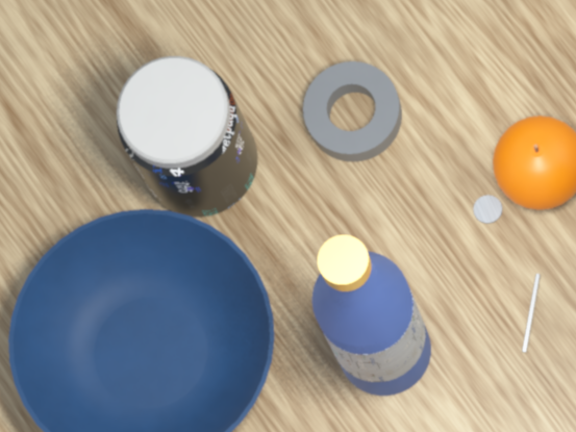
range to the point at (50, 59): 2.72m.
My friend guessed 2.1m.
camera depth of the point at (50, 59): 2.72m.
